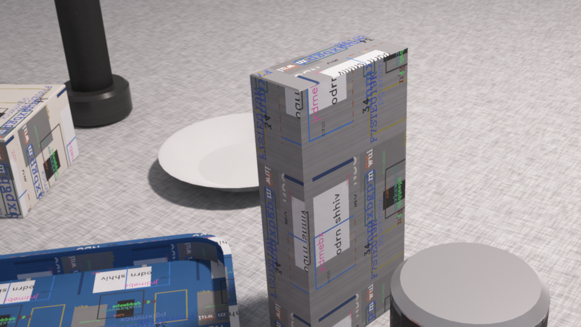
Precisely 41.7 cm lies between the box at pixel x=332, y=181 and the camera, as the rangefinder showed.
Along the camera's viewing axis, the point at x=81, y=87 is 78.3 cm out.
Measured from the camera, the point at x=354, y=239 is 44.8 cm away.
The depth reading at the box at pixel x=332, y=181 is 41.7 cm.
